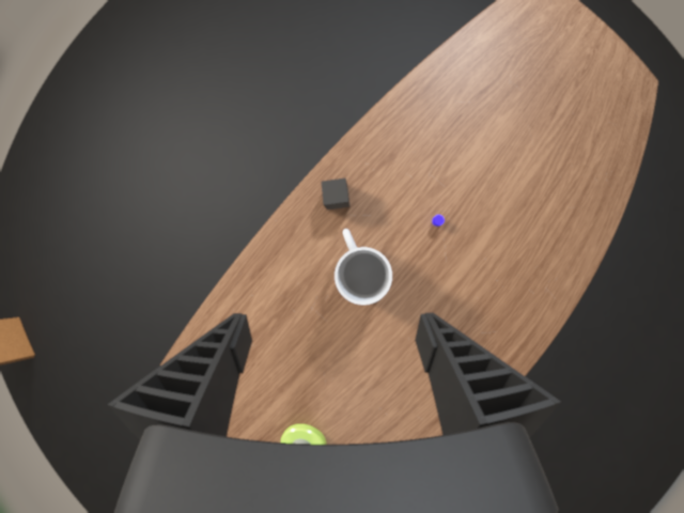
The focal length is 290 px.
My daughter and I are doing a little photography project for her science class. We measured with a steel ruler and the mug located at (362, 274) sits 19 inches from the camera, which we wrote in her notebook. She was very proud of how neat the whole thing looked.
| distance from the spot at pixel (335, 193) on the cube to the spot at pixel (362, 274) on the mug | 6 inches |
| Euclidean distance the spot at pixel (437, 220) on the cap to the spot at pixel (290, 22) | 66 inches |
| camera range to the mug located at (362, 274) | 19 inches |
